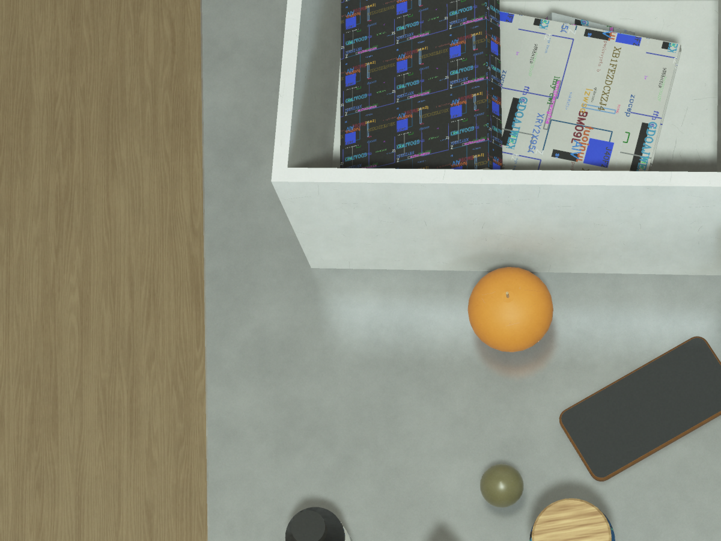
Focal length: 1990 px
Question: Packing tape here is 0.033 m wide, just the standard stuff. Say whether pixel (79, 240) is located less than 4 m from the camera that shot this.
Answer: Yes.

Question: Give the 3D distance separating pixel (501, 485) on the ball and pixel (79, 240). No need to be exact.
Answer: 1.2 m.

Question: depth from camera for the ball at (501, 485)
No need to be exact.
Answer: 1.8 m.

